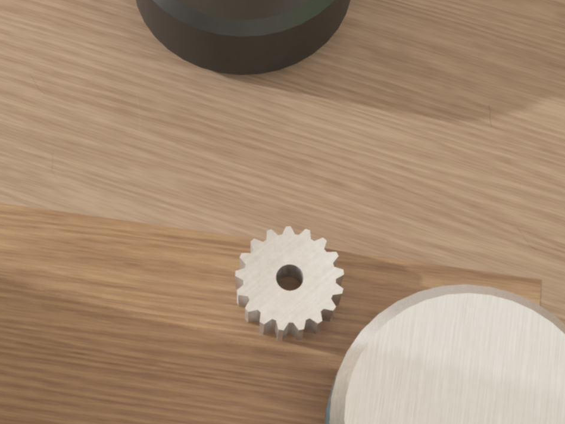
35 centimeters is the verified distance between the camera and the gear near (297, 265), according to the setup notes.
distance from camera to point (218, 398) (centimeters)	34.7
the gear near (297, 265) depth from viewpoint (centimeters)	35
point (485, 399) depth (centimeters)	31.4
